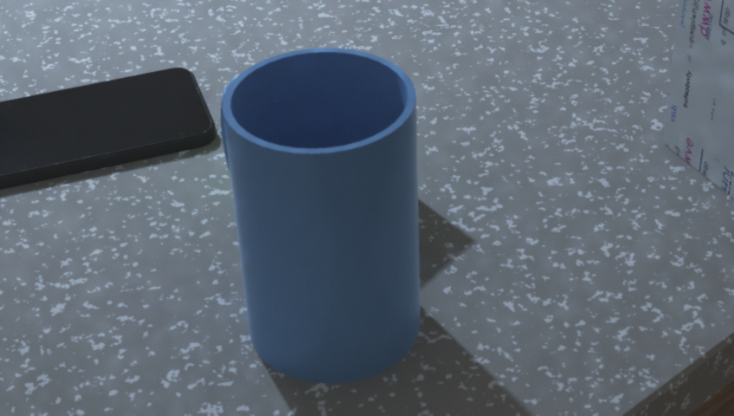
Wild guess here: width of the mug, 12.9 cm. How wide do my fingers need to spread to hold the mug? 6.9 cm.
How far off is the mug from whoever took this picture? 49 cm.
